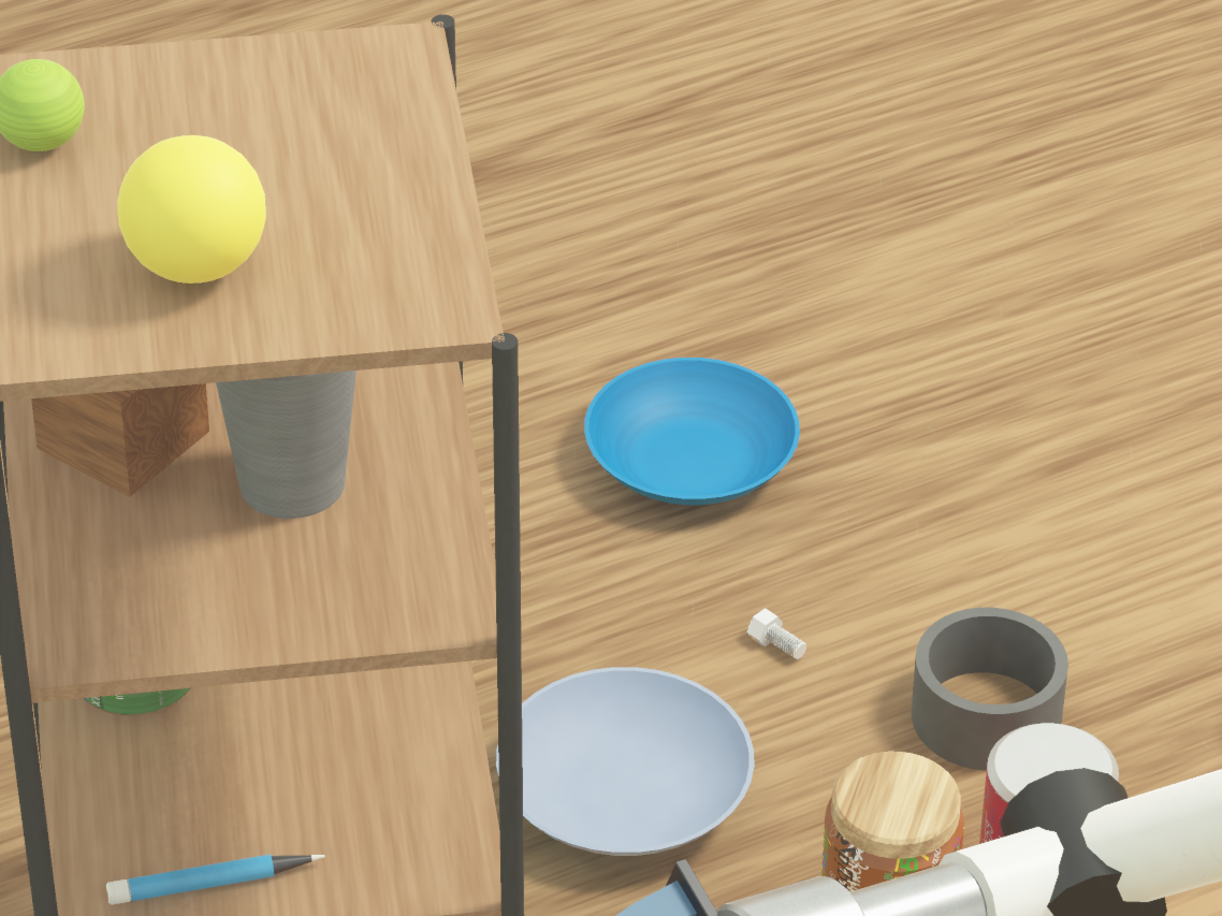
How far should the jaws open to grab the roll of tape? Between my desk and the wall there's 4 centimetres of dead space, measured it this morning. 9 centimetres
